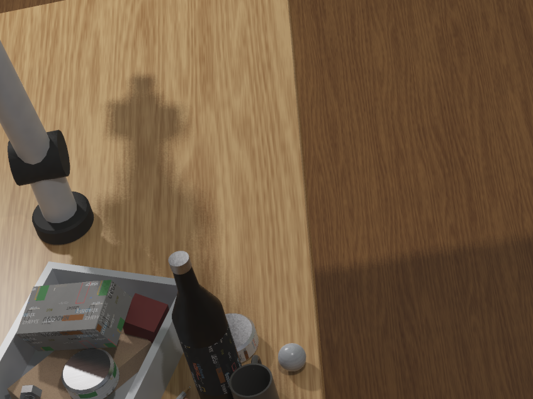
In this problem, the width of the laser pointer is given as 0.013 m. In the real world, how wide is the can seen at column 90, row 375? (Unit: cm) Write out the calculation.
Distance from the camera: about 263.1 cm
Endpoints: (66, 390), (114, 361)
Apparent size = sqrt((114 - 66)^2 + (390 - 361)^2) = 56 px
Focal length: about 1730 px
Actual size = distance from the camera * apparent size / focal length = 263.1 * 56 / 1730 = 8.5 cm
